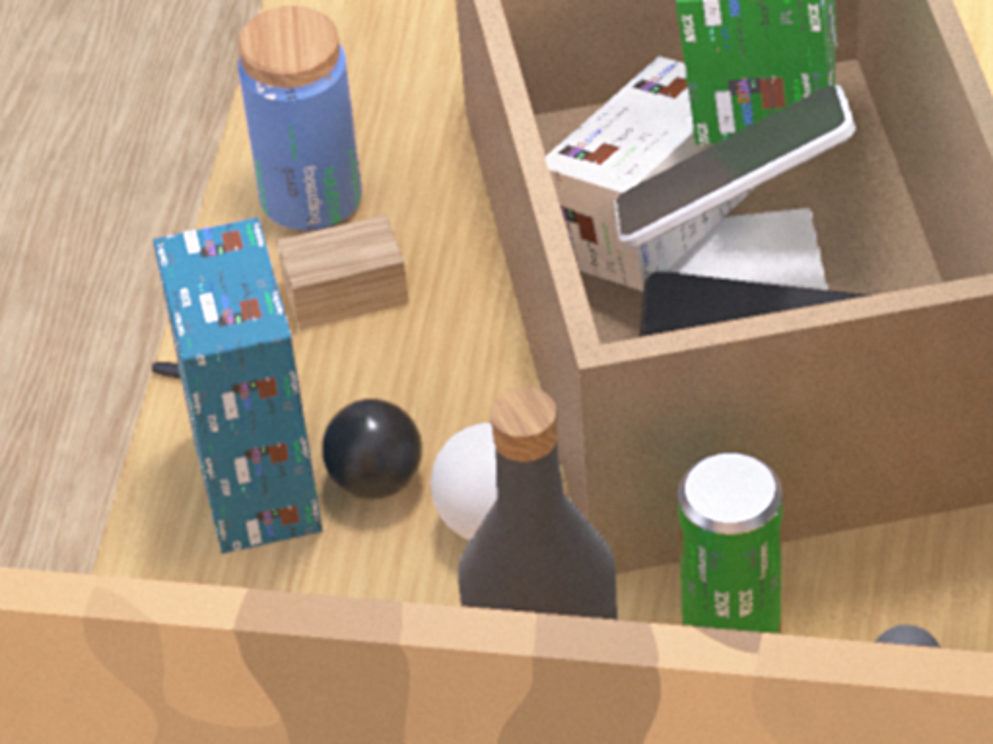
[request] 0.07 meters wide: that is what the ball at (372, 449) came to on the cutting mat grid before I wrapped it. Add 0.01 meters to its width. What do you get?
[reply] 0.08 meters
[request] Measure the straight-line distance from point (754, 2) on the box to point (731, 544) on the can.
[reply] roughly 0.41 meters
